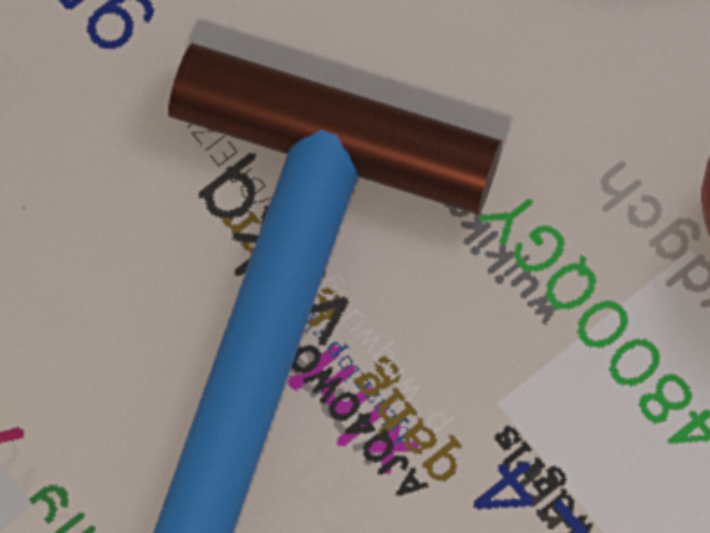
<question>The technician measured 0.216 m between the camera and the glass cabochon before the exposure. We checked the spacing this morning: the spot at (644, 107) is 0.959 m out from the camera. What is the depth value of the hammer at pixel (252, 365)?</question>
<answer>~0.924 m</answer>
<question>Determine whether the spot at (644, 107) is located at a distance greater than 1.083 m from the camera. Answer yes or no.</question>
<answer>no</answer>
